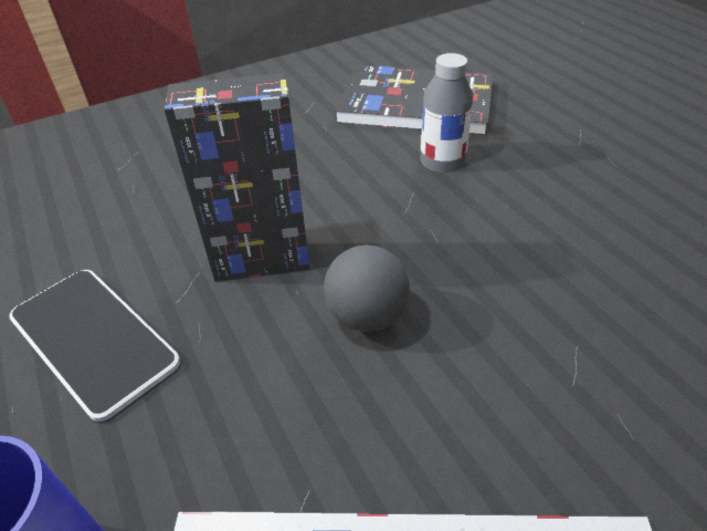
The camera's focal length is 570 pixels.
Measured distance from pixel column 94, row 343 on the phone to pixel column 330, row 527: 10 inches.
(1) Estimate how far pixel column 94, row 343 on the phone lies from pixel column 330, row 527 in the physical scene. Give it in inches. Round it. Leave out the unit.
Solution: 10
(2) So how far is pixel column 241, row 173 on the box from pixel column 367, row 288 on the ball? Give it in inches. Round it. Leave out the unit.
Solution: 5
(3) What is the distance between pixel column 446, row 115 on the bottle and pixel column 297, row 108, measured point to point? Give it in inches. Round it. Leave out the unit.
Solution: 10
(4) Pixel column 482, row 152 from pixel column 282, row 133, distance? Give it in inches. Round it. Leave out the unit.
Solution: 13
